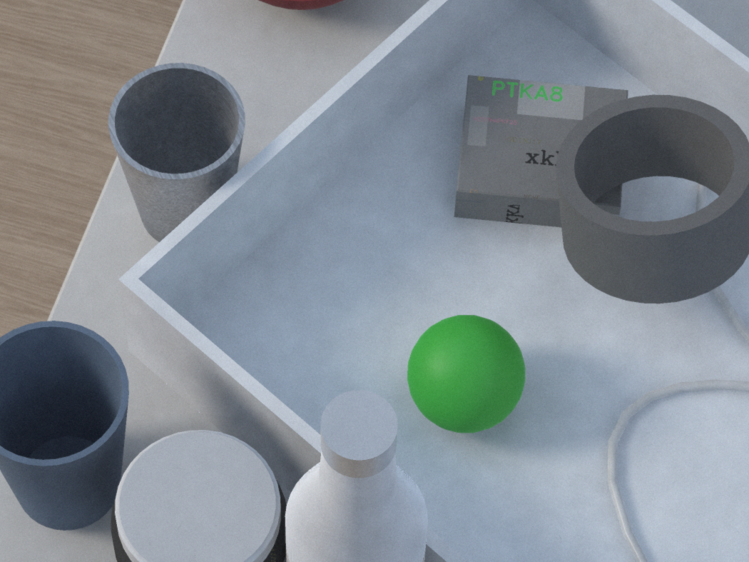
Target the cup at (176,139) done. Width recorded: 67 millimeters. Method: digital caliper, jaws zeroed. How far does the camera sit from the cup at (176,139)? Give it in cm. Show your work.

Actual size = 6.7 cm, as given
Endpoints: (122, 167), (244, 121)
Apparent size = √((244 − 122)² + (167 − 121)²) = 130 px
Focal length ≈ 2550 px
Depth = focal length × actual size / apparent size = 2550 × 6.7 / 130 = 131.4 cm
